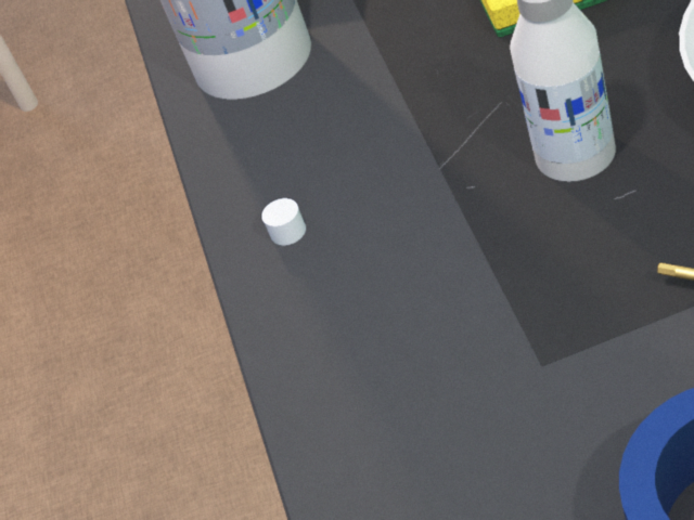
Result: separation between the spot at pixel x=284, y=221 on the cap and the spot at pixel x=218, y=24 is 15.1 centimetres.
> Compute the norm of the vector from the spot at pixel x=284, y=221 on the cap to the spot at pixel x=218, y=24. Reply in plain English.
In the real scene, the spot at pixel x=284, y=221 on the cap and the spot at pixel x=218, y=24 are separated by 15.1 centimetres, point to point.
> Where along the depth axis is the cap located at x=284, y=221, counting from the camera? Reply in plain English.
The camera is separated from the cap located at x=284, y=221 by 78.6 centimetres.
